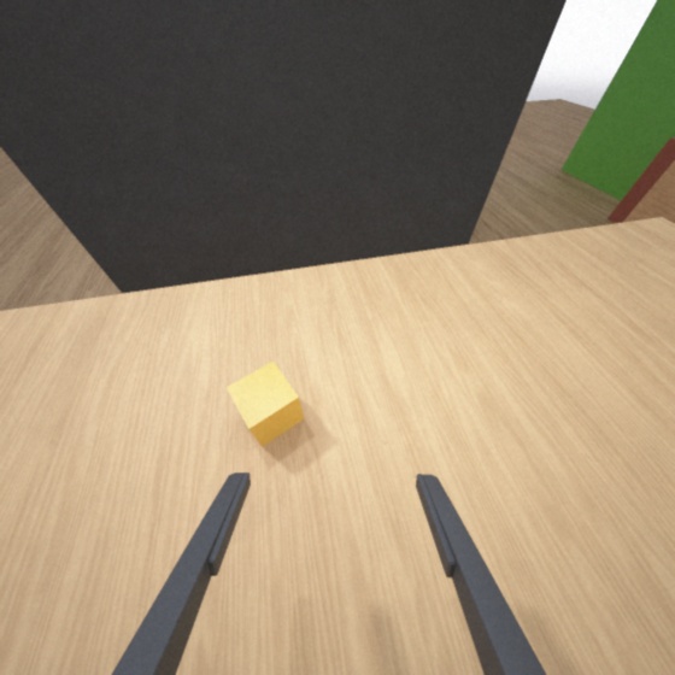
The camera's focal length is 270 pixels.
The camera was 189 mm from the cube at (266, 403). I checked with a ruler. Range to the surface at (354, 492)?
188 mm.
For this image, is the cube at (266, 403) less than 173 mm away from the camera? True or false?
False.
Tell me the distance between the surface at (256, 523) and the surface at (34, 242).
3027 mm.
